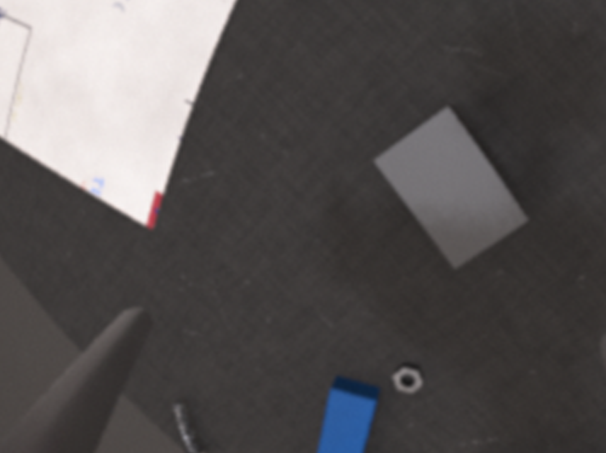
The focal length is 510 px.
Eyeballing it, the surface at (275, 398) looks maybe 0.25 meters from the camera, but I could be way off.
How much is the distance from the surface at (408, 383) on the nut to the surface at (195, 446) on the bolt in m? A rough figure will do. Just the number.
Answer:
0.14
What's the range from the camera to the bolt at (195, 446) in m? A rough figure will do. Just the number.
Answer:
0.29
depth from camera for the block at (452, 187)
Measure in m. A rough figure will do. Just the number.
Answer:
0.18
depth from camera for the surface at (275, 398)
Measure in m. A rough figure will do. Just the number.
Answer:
0.27
